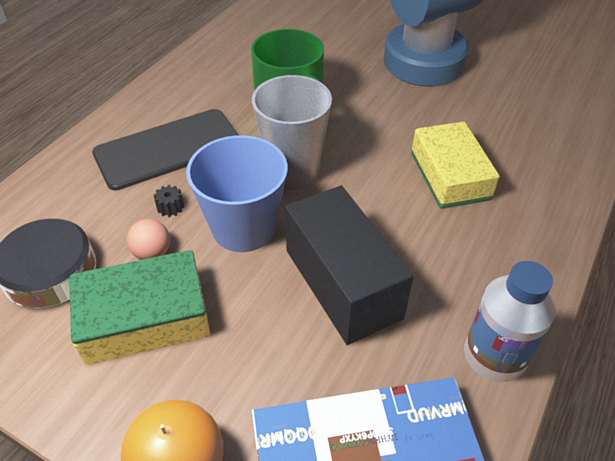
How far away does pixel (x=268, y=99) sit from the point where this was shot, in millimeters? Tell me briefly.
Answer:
Relative to the camera, pixel (x=268, y=99) sits at a depth of 618 mm.
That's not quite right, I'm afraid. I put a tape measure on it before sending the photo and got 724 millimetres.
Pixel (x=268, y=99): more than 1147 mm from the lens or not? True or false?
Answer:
false
